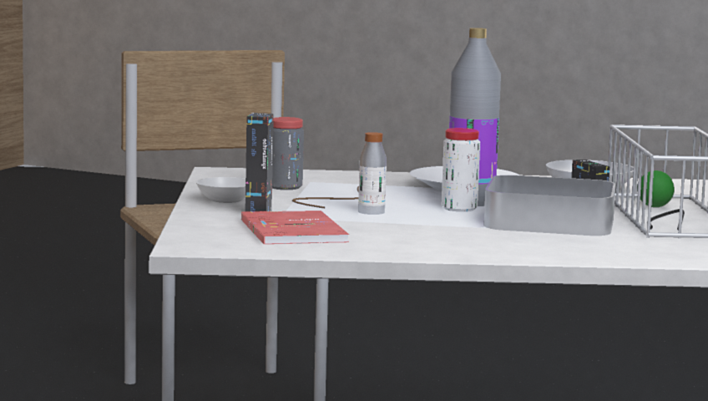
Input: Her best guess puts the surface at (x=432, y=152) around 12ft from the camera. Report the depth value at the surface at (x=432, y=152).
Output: 22.2ft
